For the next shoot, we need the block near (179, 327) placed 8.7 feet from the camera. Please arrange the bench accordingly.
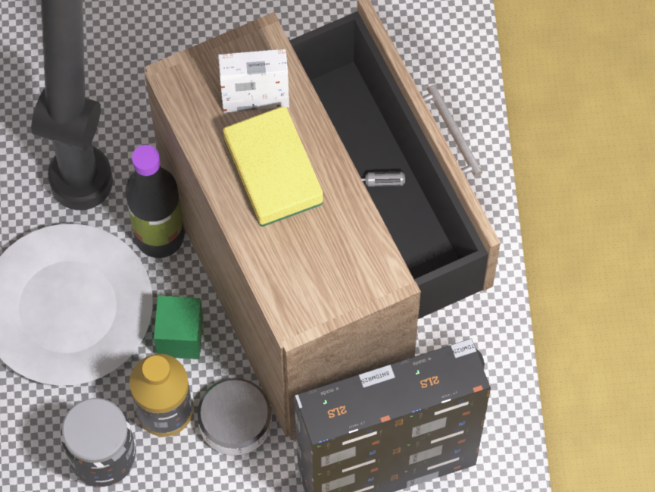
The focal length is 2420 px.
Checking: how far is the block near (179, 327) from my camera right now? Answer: 9.2 feet
